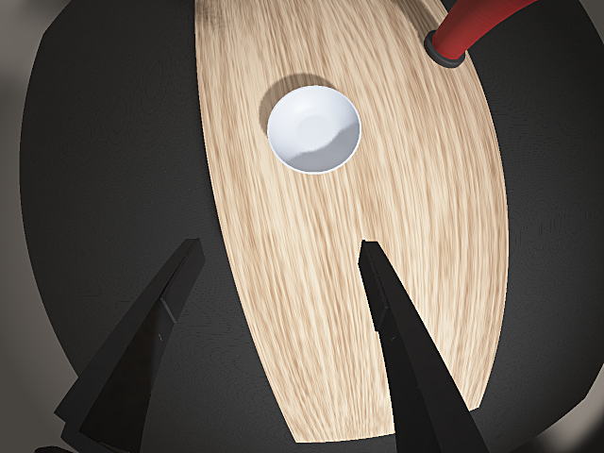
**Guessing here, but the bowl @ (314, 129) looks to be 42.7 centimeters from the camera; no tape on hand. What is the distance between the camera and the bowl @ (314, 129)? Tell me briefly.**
Estimated at 38.2 centimeters.

